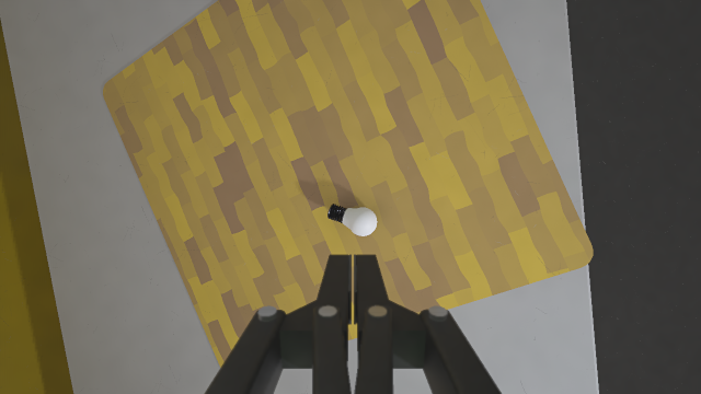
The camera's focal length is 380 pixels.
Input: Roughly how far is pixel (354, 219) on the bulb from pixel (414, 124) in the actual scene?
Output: 9.1 centimetres.
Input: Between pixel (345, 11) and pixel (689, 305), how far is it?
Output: 125.6 centimetres.
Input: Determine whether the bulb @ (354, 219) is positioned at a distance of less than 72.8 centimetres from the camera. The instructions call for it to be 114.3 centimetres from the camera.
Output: Yes.
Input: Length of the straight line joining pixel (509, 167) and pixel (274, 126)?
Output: 20.2 centimetres.
